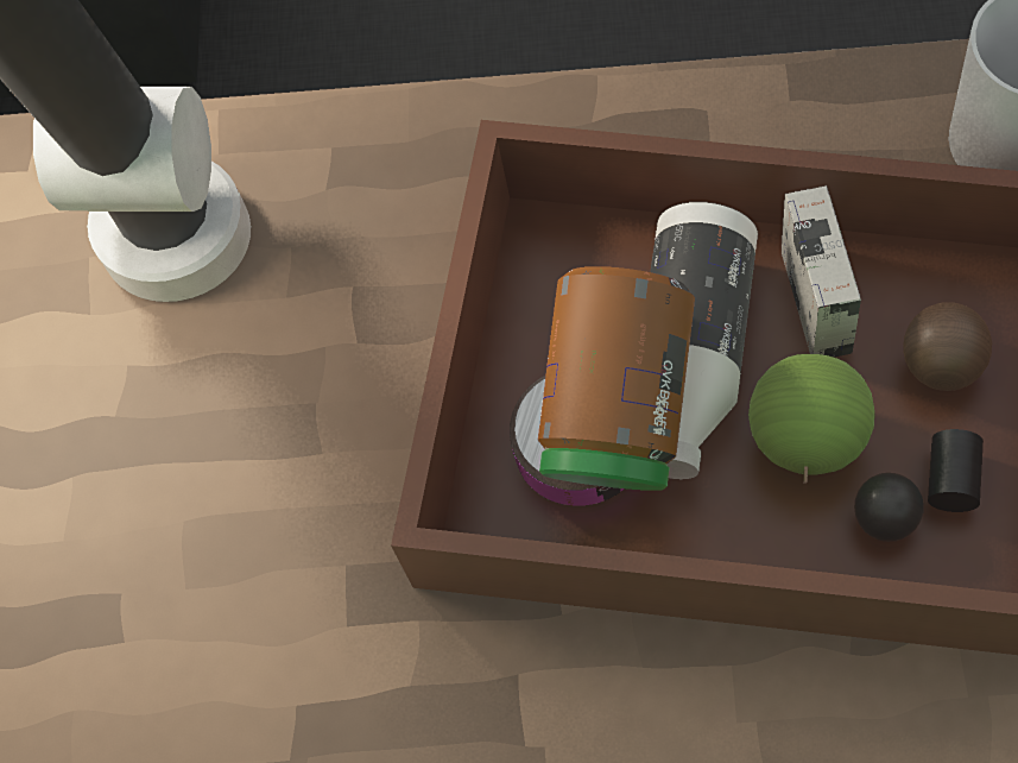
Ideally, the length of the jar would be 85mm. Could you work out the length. 124mm
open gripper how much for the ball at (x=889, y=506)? 42mm
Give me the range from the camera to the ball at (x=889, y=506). 985mm
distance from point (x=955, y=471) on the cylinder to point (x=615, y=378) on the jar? 228mm
